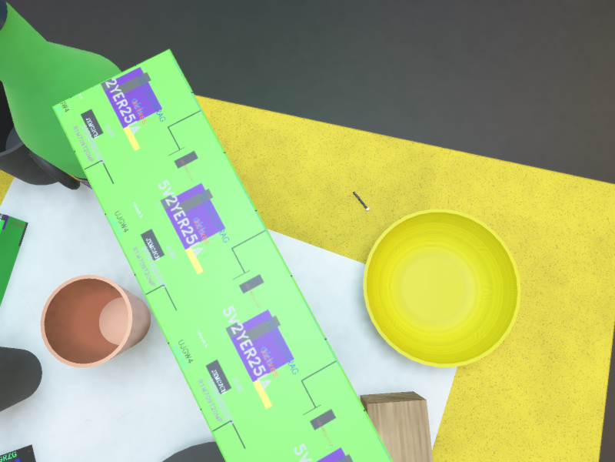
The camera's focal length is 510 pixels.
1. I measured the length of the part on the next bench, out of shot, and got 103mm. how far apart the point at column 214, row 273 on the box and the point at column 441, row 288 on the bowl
~332mm
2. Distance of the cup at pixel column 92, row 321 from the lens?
~470mm
